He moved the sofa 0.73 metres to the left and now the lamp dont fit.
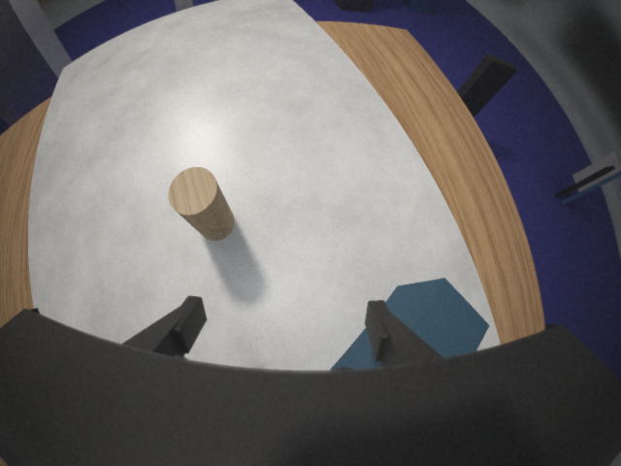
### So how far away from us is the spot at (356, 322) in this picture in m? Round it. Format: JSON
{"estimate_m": 0.15}

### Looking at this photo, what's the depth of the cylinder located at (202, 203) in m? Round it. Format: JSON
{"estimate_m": 0.11}

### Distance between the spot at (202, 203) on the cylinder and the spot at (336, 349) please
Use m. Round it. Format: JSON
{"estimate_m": 0.12}

